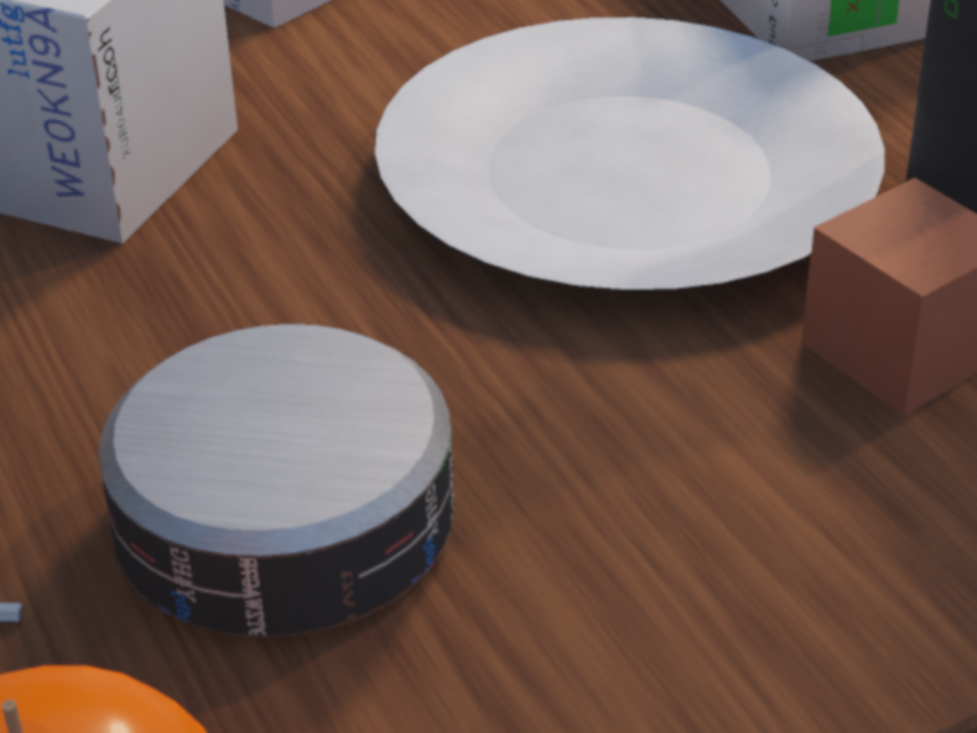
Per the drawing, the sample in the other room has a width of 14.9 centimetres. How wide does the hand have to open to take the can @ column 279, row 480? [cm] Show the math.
Depth ≈ 44.7 cm
Opposite edges: (107, 509), (452, 452)
Size in the image = sqrt((452 - 107)^2 + (509 - 452)^2) = 350 px
Focal length ≈ 1870 px
Physical size = depth * size in the image / focal length = 44.7 * 350 / 1870 = 8.4 cm
